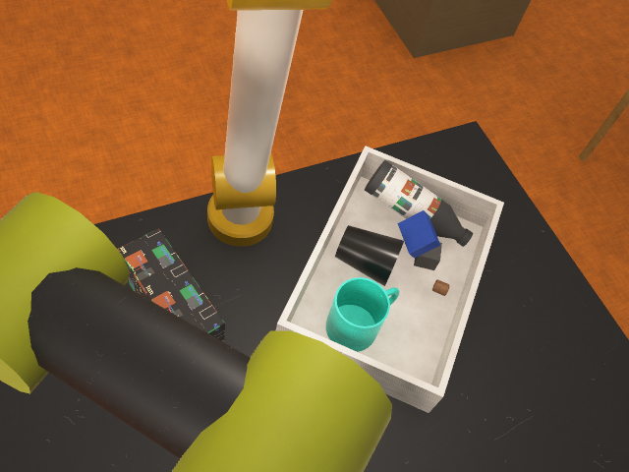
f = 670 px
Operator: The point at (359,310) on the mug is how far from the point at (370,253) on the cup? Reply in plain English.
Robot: Somewhere around 0.096 m.
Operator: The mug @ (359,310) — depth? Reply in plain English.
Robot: The depth is 1.086 m.
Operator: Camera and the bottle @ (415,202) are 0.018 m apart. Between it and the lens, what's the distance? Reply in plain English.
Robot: It looks closer to 1.135 m, so I'd double-check that 0.018 m.
